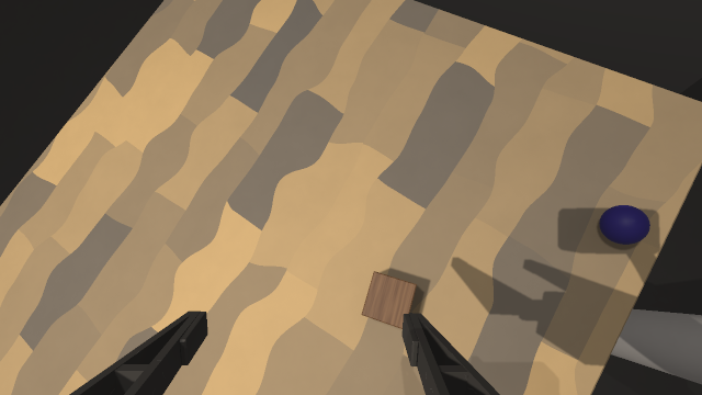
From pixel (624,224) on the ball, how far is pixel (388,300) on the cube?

238 millimetres

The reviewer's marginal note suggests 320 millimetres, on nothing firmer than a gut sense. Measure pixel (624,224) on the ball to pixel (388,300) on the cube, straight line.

238 millimetres

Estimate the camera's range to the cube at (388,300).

335 millimetres

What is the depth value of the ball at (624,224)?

321 millimetres

